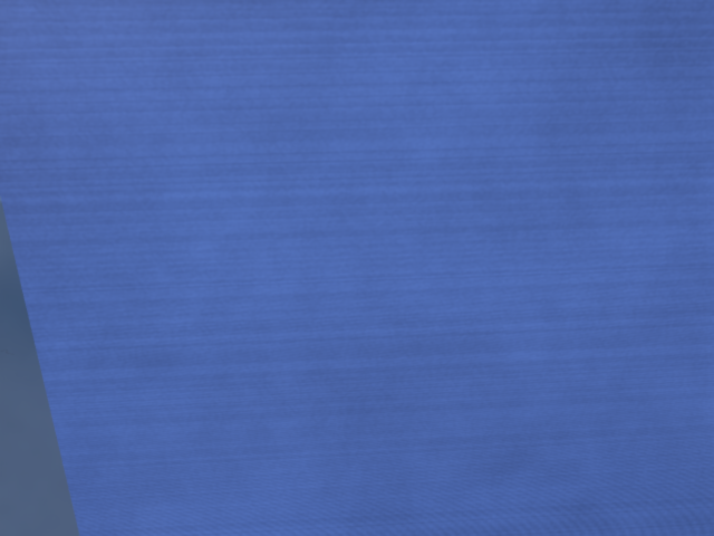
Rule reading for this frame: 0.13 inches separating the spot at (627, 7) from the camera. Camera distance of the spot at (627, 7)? It looks closer to 6 inches, so I'd double-check that 0.13 inches.
